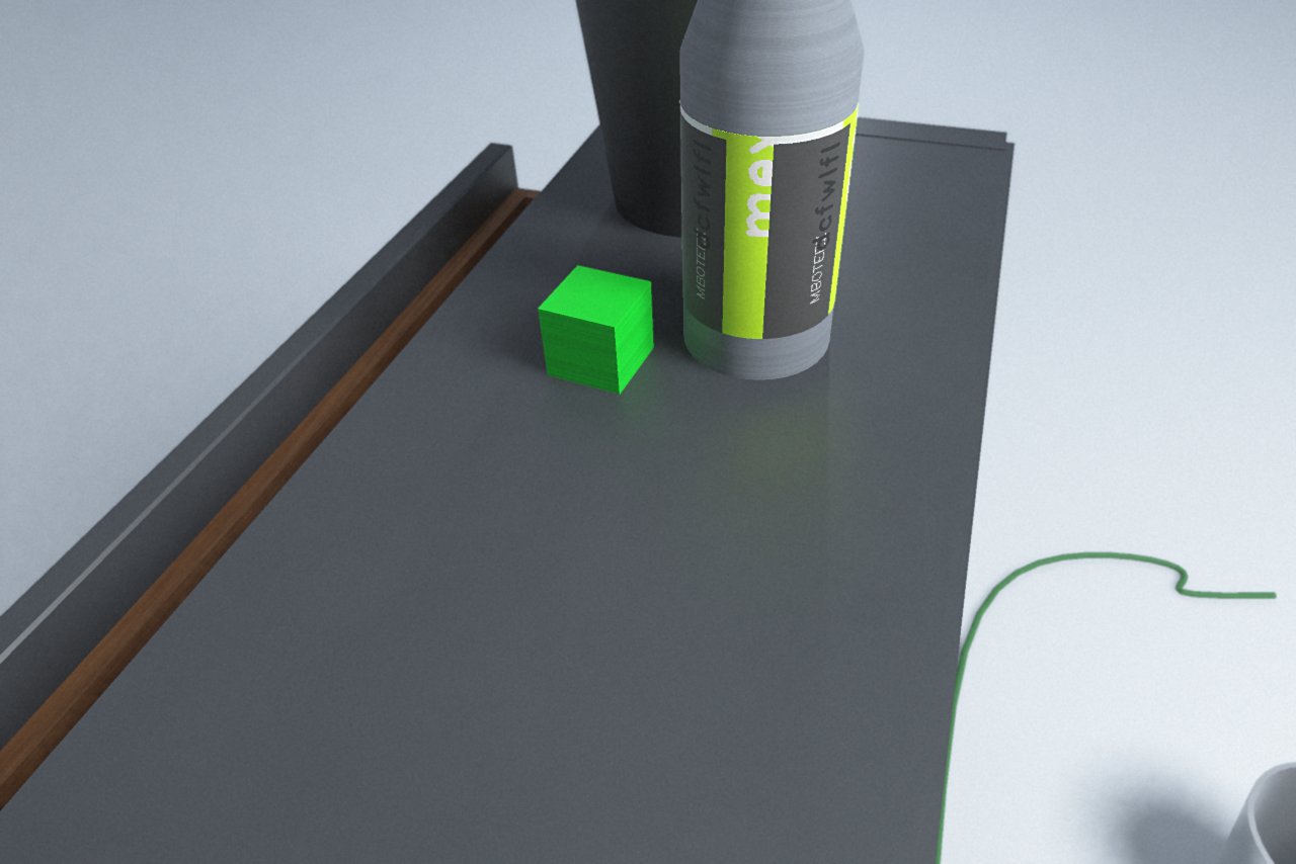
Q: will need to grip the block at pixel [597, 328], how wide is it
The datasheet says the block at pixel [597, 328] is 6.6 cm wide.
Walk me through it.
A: Actual size = 6.6 cm (as stated)
There's nothing to calculate: the width is 6.6 cm.
